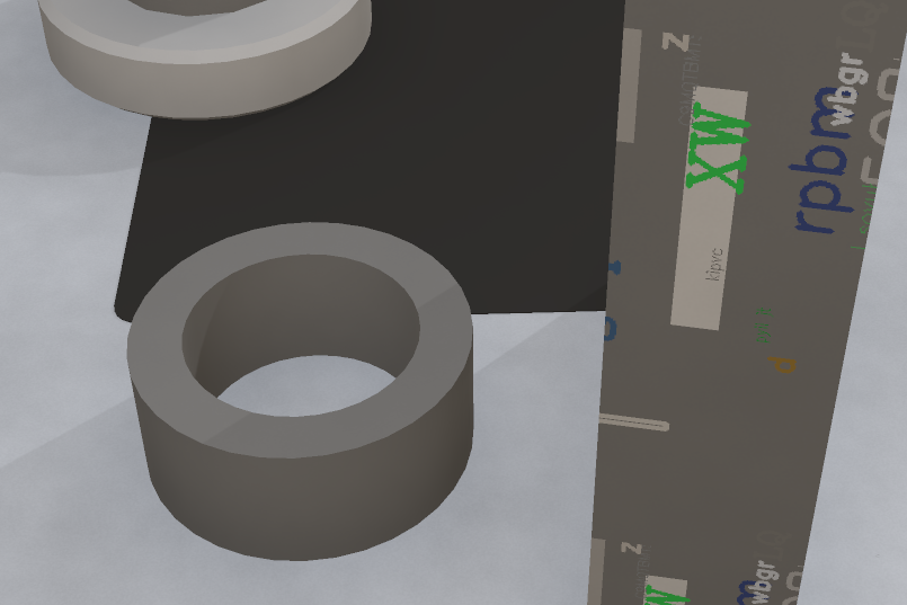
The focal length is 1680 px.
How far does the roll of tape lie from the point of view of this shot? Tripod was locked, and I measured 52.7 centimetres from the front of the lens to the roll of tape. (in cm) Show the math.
Distance = 52.7 cm (your figure)
No estimate is needed, so the answer is 52.7 cm.
